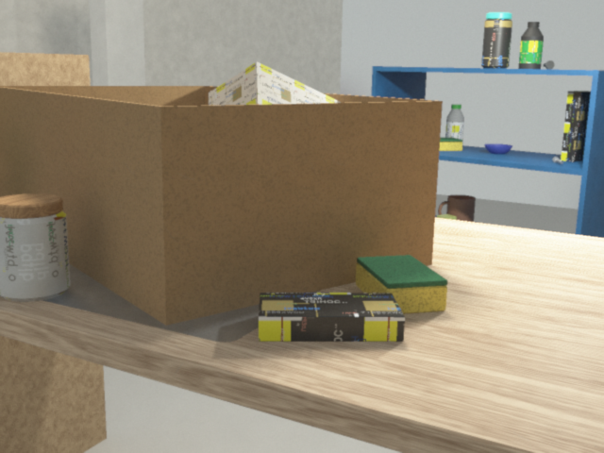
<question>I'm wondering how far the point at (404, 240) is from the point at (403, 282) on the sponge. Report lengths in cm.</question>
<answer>16.6 cm</answer>
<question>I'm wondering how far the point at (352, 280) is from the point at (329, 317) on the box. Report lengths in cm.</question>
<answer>19.7 cm</answer>
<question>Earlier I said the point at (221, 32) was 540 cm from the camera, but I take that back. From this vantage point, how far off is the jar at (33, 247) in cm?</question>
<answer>75.8 cm</answer>
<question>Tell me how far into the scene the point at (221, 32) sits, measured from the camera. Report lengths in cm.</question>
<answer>500.5 cm</answer>
